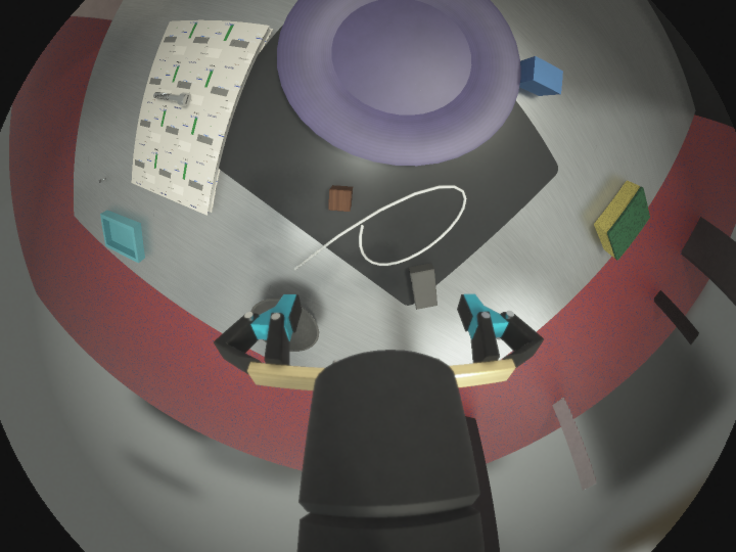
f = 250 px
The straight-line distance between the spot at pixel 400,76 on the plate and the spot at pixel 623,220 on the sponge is 328 millimeters.
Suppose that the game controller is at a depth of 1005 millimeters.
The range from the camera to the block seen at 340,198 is 219 millimeters.
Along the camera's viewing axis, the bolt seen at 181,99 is 150 millimeters out.
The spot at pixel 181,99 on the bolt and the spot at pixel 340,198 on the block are 206 millimeters apart.
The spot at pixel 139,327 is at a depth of 1368 millimeters.
